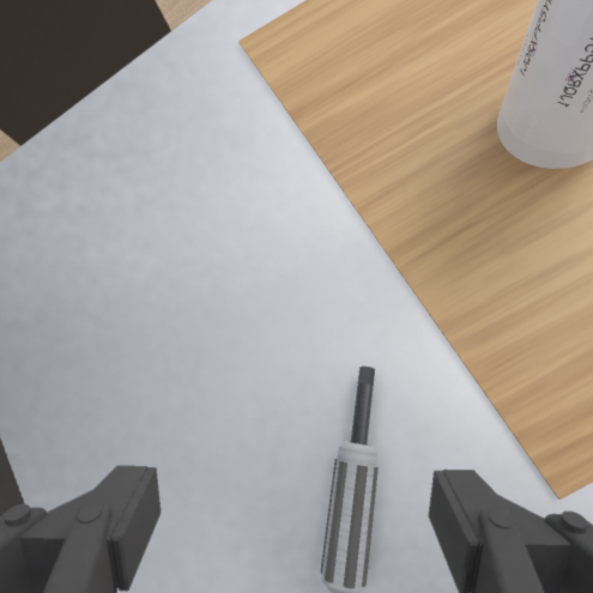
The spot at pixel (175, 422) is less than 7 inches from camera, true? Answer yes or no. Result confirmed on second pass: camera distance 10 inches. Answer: no
